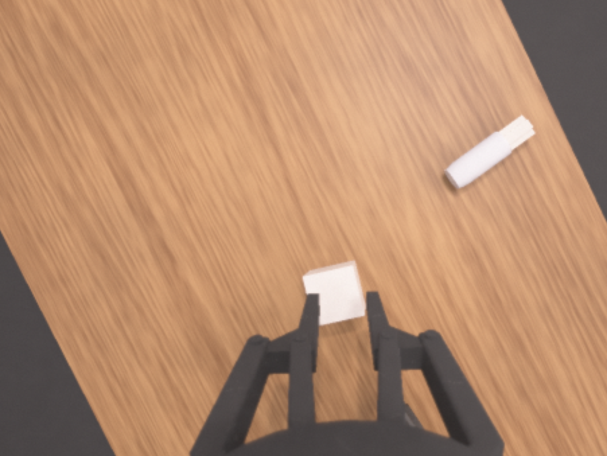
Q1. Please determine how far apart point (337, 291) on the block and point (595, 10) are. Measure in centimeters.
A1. 20.1 cm.

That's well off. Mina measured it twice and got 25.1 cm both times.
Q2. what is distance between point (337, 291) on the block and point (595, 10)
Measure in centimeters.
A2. 25.1 cm.

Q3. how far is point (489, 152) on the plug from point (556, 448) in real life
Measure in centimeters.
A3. 21.1 cm.

